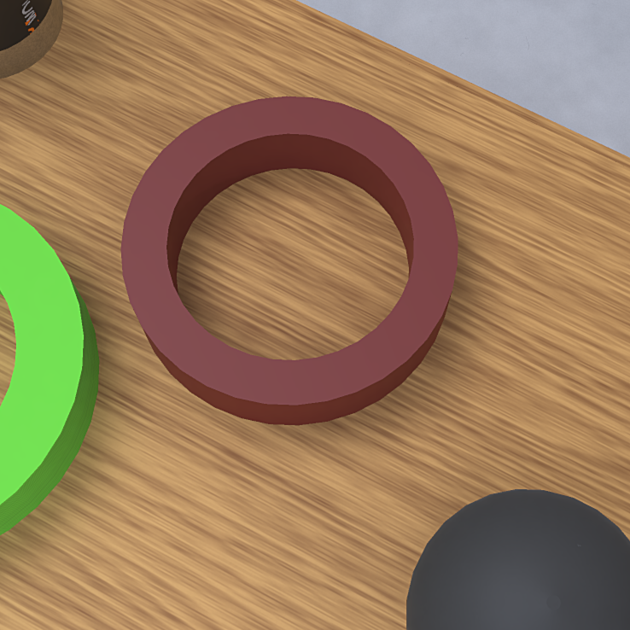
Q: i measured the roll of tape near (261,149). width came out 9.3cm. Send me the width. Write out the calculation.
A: Actual span = 9.3 cm (your figure)
There's nothing to calculate: the width is 9.3 cm.
